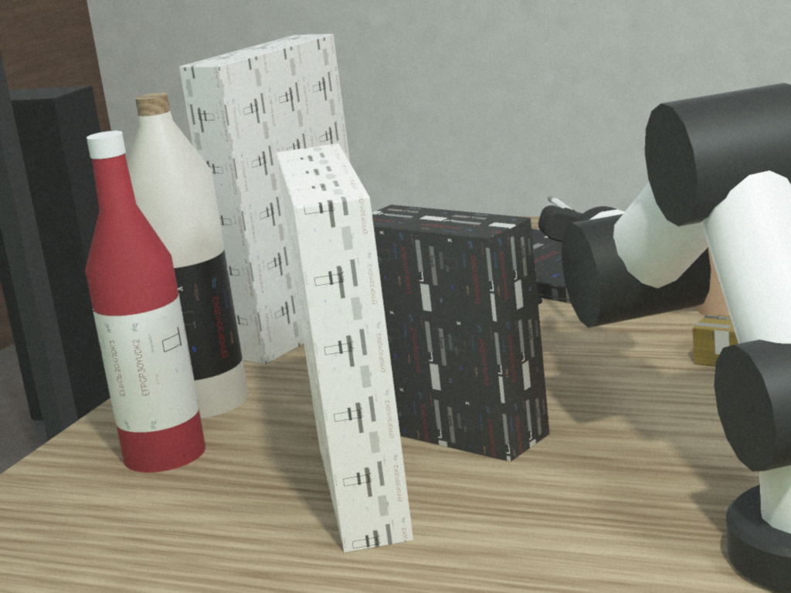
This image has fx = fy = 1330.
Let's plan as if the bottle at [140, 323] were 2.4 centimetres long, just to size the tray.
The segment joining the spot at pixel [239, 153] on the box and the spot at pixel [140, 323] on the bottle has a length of 27.4 centimetres.
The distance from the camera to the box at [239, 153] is 135.9 centimetres.
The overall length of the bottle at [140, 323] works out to 30.6 centimetres.
